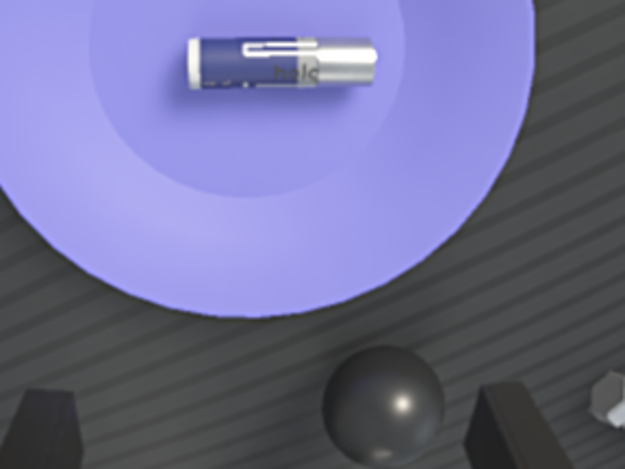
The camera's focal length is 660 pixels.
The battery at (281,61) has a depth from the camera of 0.221 metres.
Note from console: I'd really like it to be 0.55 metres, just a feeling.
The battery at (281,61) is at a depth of 0.221 metres.
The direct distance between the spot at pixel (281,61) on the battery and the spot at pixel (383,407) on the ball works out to 0.145 metres.
